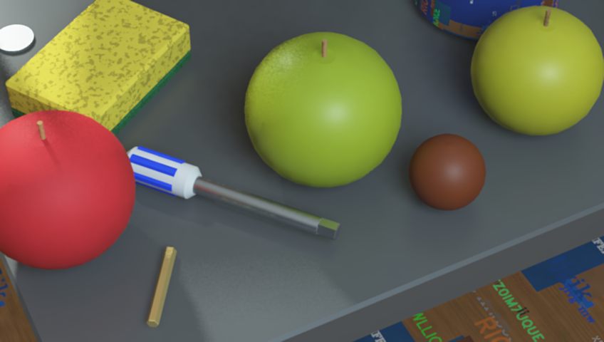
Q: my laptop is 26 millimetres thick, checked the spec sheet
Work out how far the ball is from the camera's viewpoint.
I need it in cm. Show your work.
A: Actual size: about 3.8 cm
Edge pixels: (413, 155), (481, 189)
Size in the image = sqrt((481 - 413)^2 + (189 - 155)^2) = 76 px
Focal length: about 1260 px
Distance from the camera = focal length * actual size / size in the image = 1260 * 3.8 / 76 = 63.0 cm
